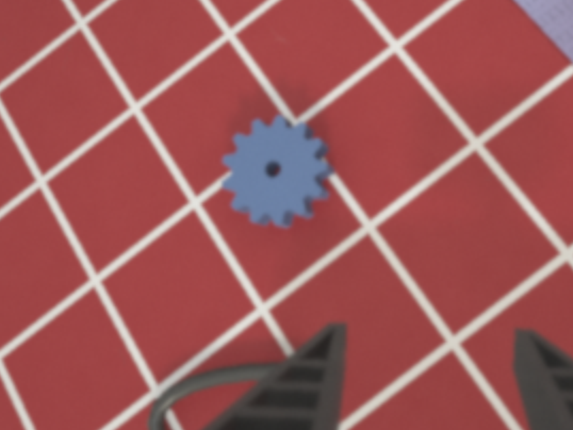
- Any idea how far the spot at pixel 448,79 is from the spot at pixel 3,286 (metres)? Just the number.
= 0.184
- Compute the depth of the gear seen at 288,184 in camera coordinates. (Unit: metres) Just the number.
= 0.238
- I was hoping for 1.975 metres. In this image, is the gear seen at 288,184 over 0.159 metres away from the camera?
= yep
